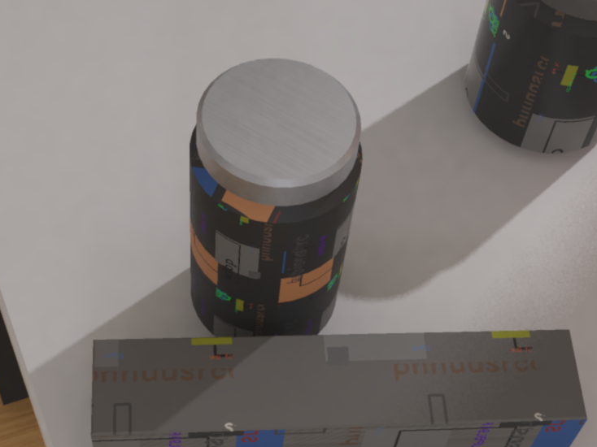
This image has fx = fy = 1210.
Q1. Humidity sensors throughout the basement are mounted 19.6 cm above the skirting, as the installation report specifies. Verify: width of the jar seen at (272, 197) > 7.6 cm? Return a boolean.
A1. false

